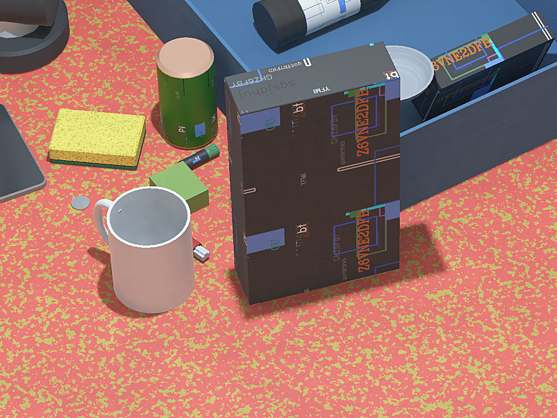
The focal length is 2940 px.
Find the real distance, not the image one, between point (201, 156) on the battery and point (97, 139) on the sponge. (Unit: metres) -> roughly 0.12 metres
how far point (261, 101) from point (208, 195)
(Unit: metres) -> roughly 0.32 metres
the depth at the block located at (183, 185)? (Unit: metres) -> roughly 3.33 metres
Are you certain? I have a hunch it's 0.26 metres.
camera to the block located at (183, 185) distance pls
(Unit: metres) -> roughly 3.33 metres
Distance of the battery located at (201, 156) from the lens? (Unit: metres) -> roughly 3.38 metres
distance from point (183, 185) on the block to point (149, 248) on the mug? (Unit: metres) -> roughly 0.19 metres
